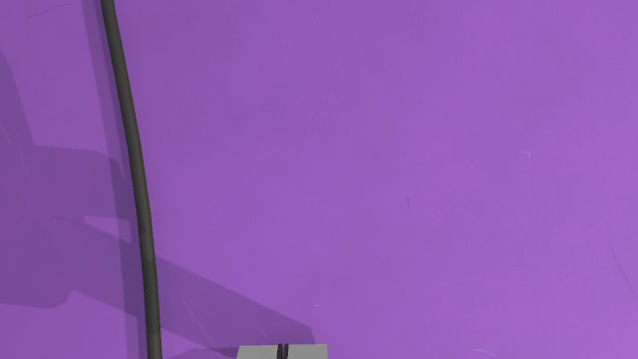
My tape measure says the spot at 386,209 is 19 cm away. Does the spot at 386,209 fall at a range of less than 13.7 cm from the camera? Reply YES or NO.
NO
